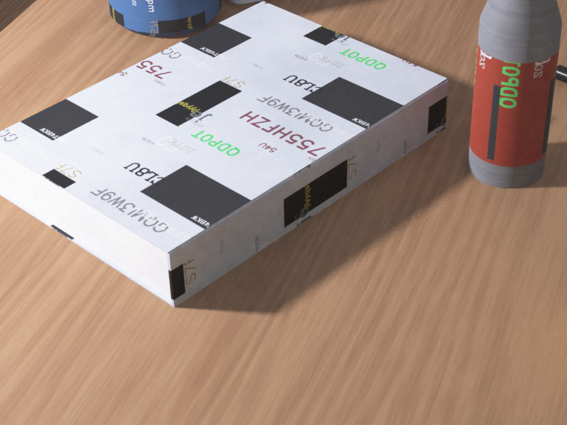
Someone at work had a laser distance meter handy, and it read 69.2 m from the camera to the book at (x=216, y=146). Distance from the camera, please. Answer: It looks closer to 69.2 cm, so I'd double-check that 69.2 m.
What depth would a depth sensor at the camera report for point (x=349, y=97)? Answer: 73.1 cm
